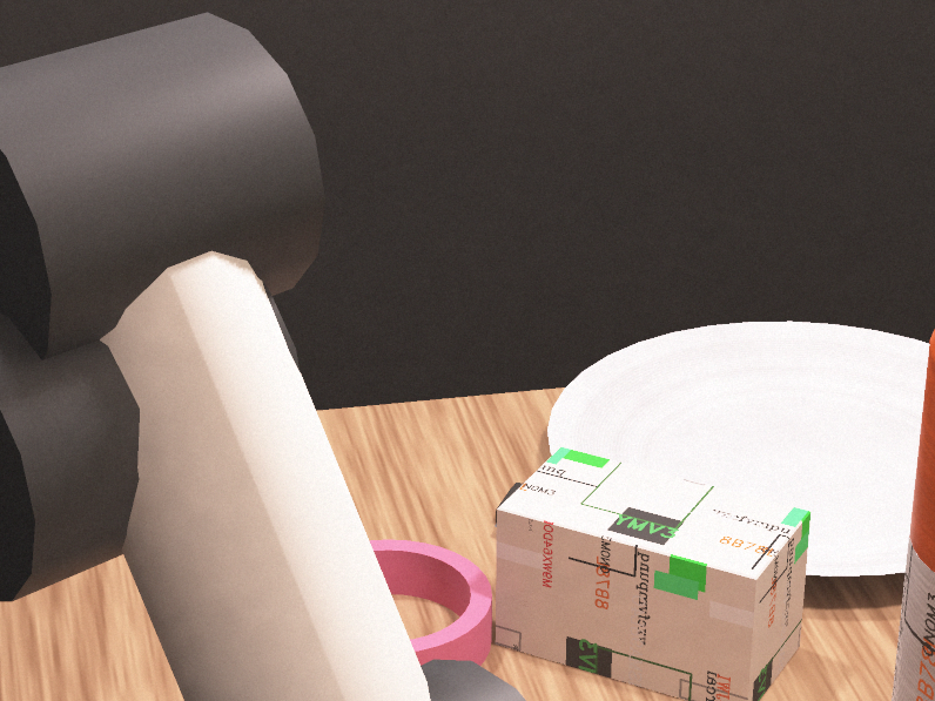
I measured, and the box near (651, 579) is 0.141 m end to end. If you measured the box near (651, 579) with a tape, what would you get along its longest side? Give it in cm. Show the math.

Real size = 14.1 cm (your figure)
Answer: 14.1 cm
